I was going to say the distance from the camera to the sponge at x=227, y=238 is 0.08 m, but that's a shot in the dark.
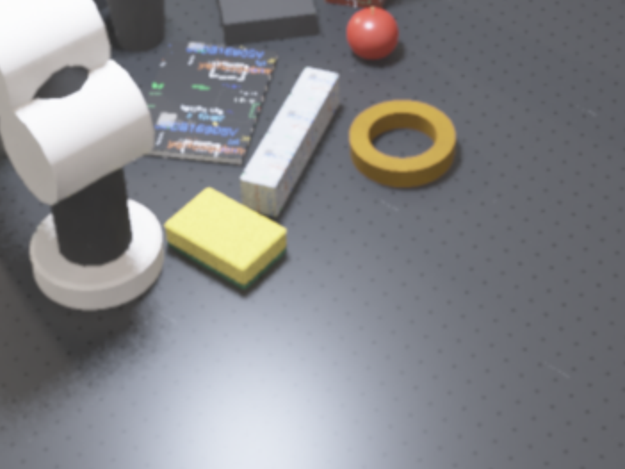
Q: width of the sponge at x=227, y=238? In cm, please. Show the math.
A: Depth ≈ 156.6 cm
Endpoints: (208, 267), (242, 208)
Size in pixels = √((242 − 208)² + (267 − 208)²) = 68 px
Focal length ≈ 1540 px
Actual size = depth × size in pixels ÷ focal length = 156.6 × 68 ÷ 1540 = 6.9 cm
